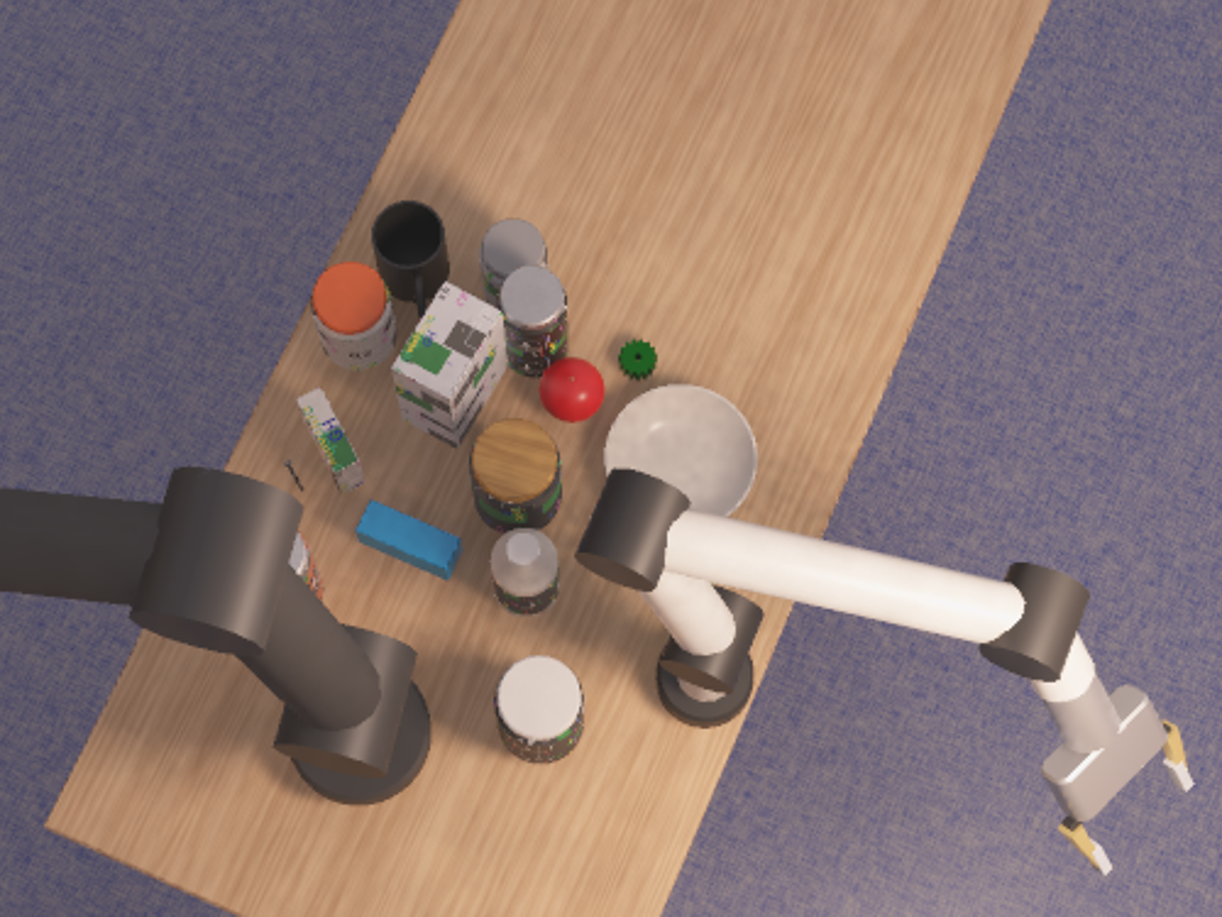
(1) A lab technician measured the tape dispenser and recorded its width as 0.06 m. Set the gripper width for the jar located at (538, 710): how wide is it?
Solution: 0.08 m
